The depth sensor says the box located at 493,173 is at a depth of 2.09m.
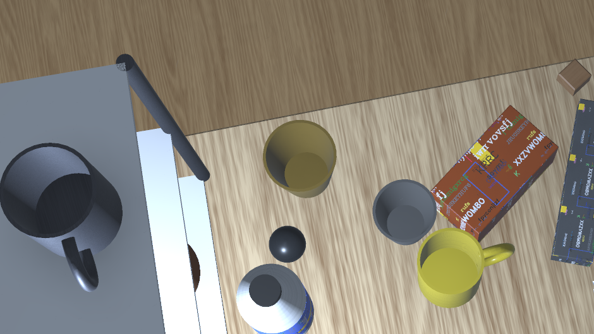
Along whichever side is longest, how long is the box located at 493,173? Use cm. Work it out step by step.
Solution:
Depth ≈ 209.0 cm (from the question)
Opposite edges: (450, 221), (536, 127)
Apparent size = √((536 − 450)² + (221 − 127)²) = 127 px
Focal length ≈ 1530 px
Actual size = depth × apparent size / focal length = 209.0 × 127 / 1530 = 17.3 cm
